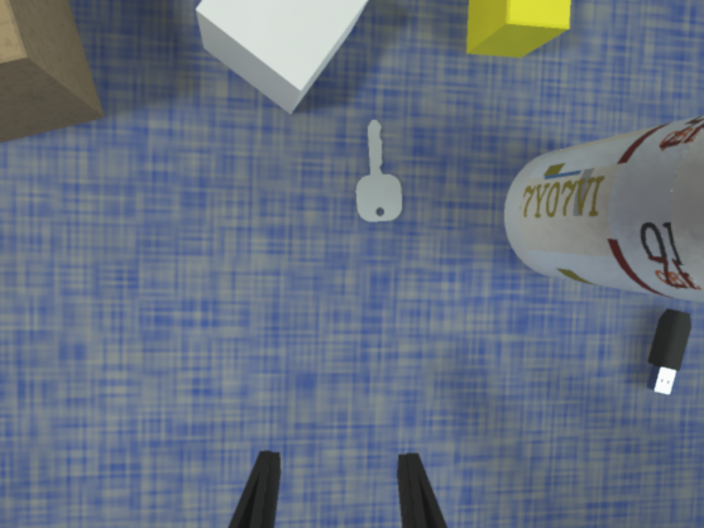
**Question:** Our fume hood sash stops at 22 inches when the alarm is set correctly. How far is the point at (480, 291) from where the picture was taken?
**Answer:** 10.8 inches

